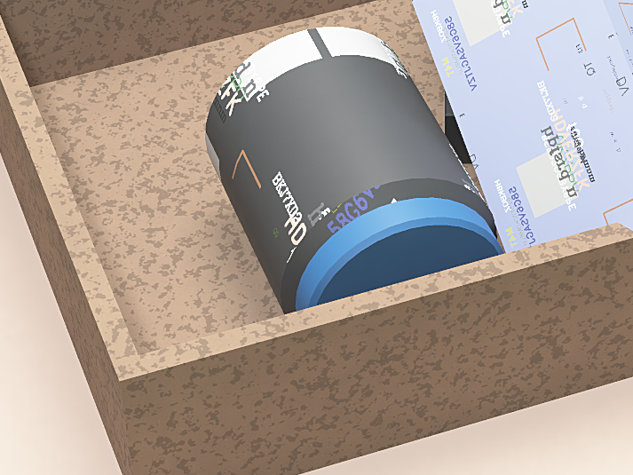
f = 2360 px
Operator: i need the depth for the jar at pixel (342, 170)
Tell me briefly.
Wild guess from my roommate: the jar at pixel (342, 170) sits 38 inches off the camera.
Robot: Roughly 33.9 inches from the viewpoint.
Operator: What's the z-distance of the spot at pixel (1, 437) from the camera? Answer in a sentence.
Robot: The spot at pixel (1, 437) sits about 35.1 inches away.
